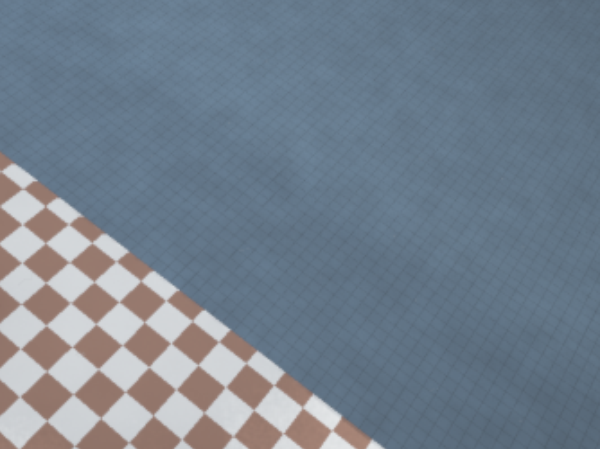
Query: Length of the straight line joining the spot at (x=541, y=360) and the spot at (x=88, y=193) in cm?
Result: 76 centimeters
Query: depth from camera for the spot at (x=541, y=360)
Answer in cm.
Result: 117.2 centimeters
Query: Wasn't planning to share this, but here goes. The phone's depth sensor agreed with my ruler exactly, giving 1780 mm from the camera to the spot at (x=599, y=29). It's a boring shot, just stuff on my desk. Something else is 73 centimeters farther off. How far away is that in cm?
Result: 251 centimeters
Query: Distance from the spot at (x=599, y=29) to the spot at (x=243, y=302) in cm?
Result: 117.6 centimeters
